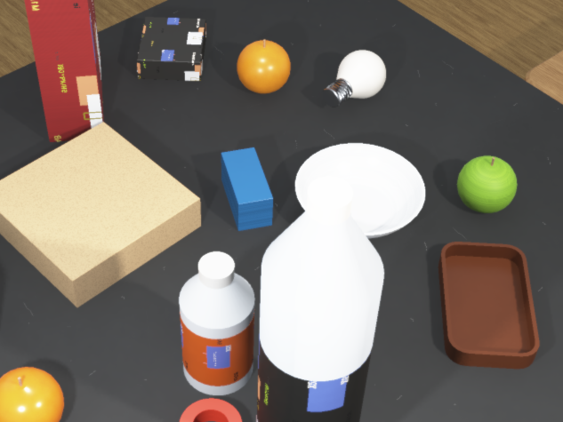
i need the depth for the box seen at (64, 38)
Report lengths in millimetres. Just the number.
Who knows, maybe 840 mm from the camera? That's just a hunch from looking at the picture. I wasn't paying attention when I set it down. 1058
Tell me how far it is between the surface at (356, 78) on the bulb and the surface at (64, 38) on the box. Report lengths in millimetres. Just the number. 338
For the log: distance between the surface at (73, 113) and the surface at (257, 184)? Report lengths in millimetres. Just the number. 232
